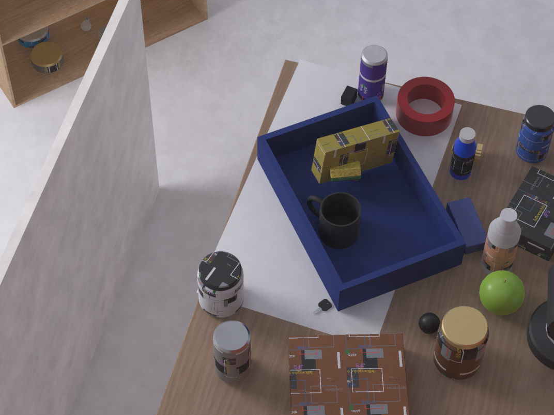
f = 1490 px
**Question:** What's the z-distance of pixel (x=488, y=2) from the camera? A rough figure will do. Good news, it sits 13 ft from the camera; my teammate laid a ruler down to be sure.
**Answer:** It's 13 ft away.

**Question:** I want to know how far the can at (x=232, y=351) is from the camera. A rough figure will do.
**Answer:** 8 ft from the camera.

